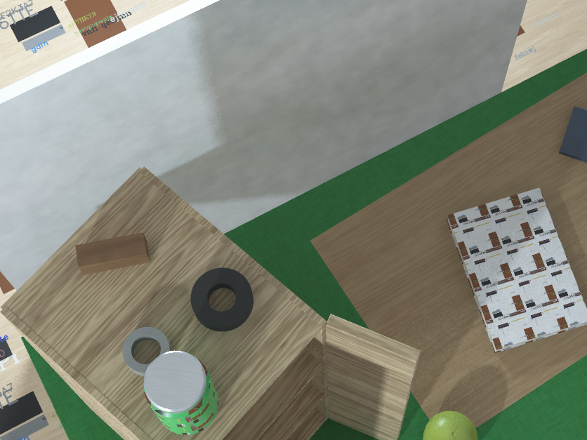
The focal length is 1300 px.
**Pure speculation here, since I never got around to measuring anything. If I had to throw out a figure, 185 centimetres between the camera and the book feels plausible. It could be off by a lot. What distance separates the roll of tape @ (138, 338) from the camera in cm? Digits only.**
142

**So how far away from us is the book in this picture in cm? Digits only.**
204

